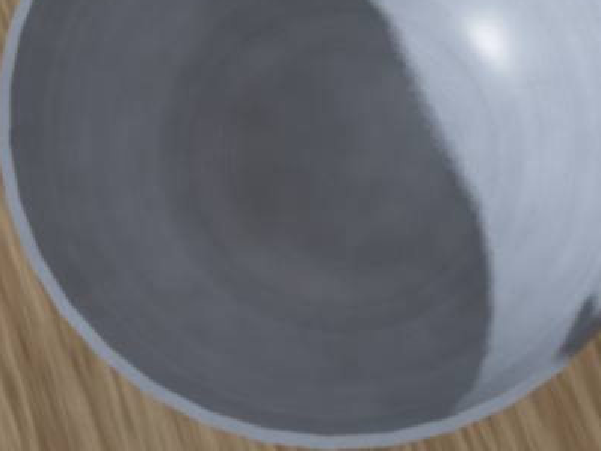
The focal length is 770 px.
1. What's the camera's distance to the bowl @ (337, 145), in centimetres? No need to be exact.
24
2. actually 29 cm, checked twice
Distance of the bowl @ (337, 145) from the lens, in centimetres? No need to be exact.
29
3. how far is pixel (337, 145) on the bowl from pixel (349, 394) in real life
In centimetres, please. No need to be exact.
10
